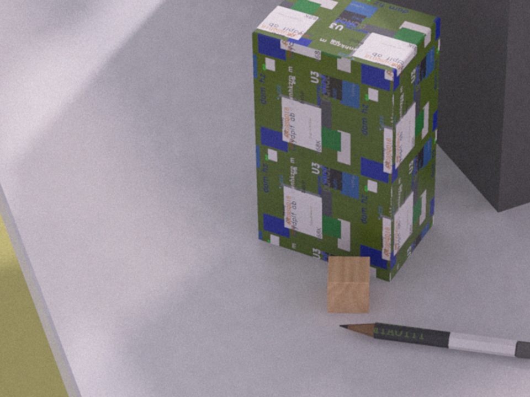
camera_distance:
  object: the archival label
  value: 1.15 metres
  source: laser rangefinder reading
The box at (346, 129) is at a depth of 1.3 metres.
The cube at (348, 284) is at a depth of 1.32 metres.
